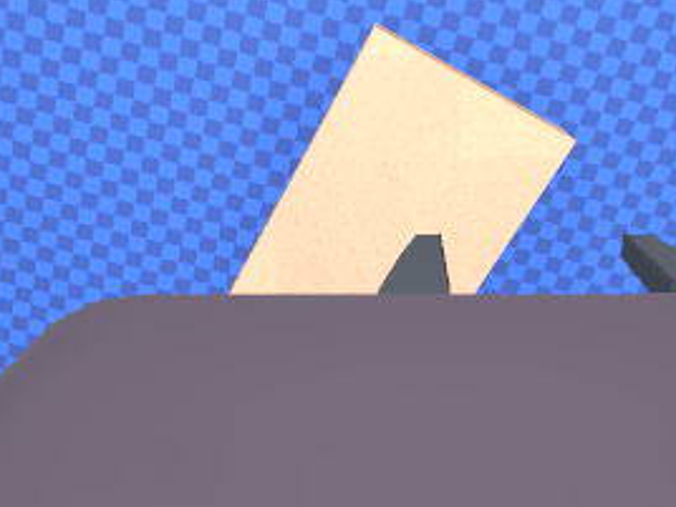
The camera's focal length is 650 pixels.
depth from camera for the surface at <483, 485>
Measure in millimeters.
I'd estimate 31 millimetres.
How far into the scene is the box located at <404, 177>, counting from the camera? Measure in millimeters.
Around 306 millimetres.
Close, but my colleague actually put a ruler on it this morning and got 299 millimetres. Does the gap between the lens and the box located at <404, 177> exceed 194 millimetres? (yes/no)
Yes
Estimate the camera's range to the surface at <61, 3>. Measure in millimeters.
It's 297 millimetres away.
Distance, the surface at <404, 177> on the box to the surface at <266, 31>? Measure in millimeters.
I get 94 millimetres.
